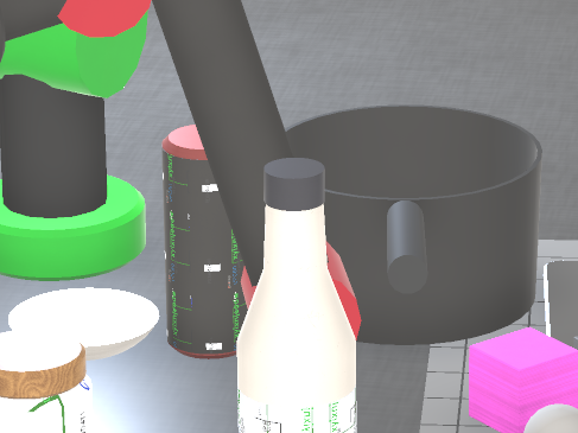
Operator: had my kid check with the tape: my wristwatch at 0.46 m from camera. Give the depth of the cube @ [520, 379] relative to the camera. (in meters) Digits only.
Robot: 1.88
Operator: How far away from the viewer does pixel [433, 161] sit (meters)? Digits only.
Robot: 2.15
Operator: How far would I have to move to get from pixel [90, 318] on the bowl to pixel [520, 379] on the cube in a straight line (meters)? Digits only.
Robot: 0.31
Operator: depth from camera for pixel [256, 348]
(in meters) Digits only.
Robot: 1.66
